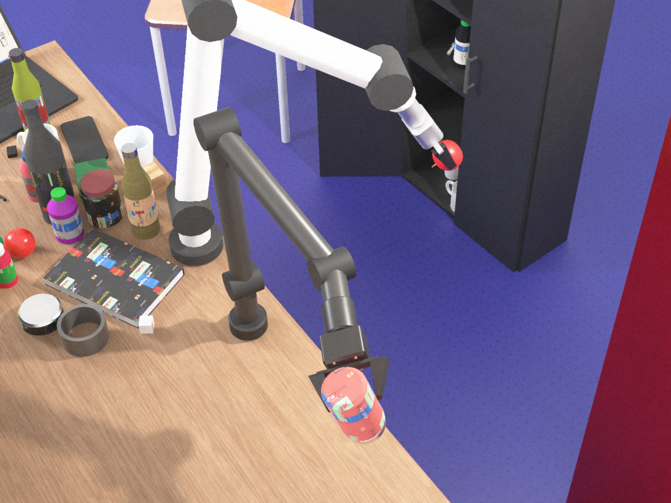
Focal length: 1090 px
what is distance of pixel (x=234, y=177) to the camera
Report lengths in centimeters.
Its depth is about 185 cm.
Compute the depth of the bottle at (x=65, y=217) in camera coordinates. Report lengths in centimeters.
Looks like 223 cm.
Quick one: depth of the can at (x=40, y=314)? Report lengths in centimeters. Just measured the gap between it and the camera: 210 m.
Roughly 211 cm. The 210 m figure must have the wrong number or unit.
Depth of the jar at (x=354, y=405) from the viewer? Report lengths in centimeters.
About 156 cm.
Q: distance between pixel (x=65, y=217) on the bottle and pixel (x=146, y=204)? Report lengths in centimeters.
About 17 cm.
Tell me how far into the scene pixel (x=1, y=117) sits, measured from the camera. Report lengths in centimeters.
I'd say 254 cm.
